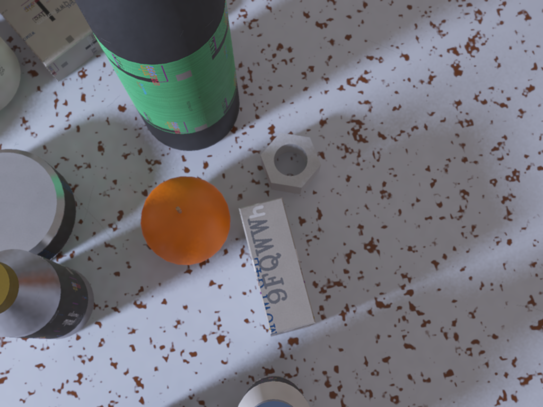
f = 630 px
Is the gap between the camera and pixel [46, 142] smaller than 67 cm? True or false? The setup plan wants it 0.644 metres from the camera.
true
